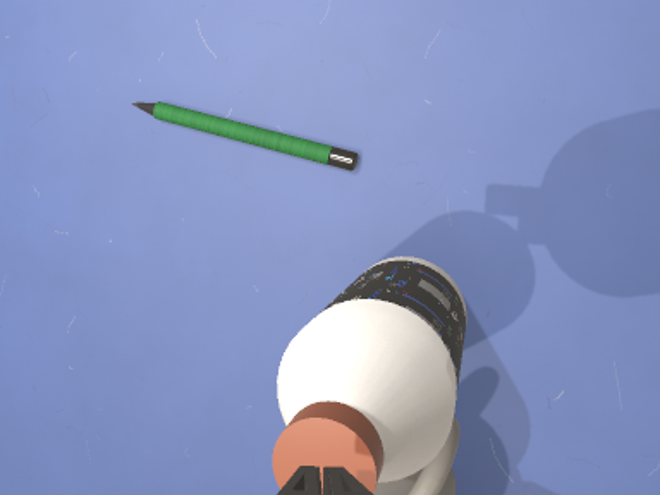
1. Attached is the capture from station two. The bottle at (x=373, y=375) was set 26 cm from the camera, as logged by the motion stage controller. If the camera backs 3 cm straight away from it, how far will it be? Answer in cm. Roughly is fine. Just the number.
29
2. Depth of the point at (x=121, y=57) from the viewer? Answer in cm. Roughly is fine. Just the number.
48
